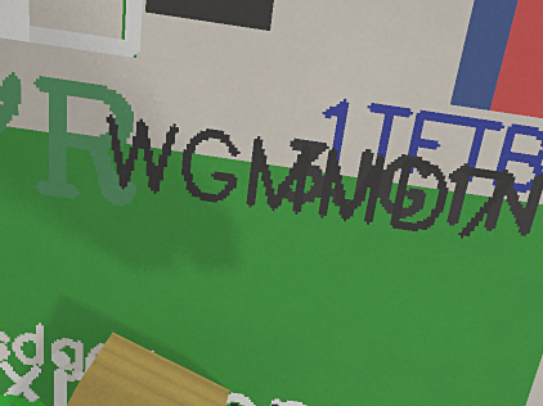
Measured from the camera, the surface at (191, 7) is 9.9cm away.
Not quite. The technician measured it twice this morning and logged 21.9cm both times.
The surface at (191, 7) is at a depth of 21.9cm.
